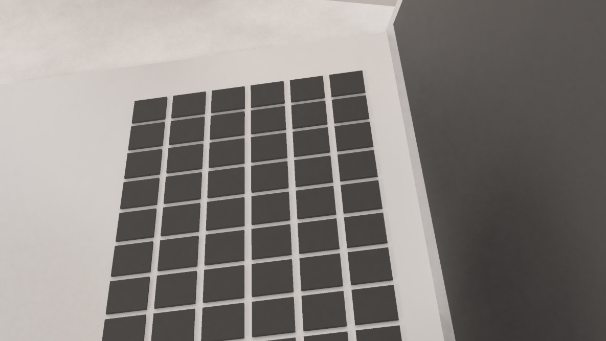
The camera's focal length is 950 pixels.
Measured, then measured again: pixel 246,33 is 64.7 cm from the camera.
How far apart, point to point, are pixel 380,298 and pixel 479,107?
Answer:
10 cm
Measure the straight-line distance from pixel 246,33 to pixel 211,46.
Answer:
2.6 cm
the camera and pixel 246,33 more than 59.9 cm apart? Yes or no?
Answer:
yes
